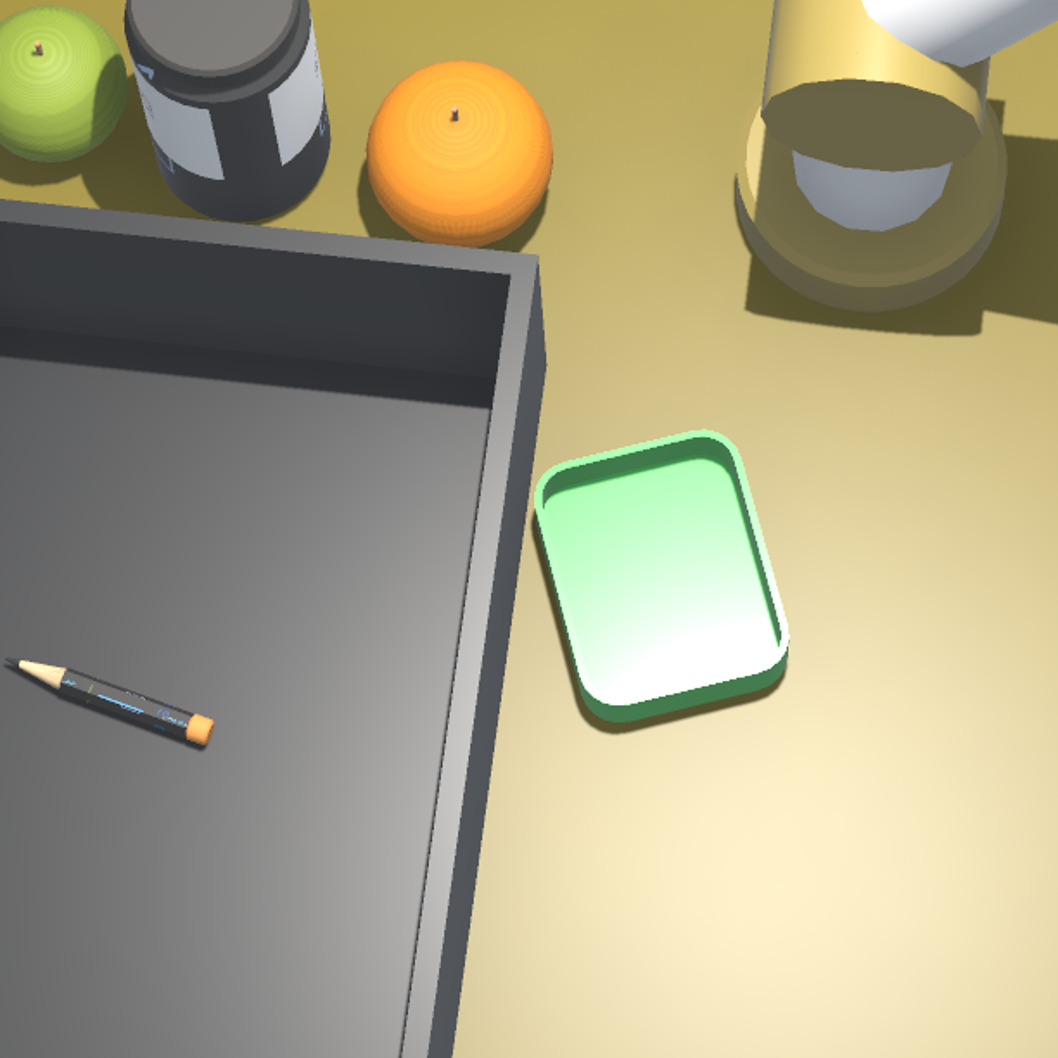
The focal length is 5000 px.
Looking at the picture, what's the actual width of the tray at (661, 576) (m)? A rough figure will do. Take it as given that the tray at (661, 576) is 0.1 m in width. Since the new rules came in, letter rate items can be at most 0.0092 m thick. 0.1 m
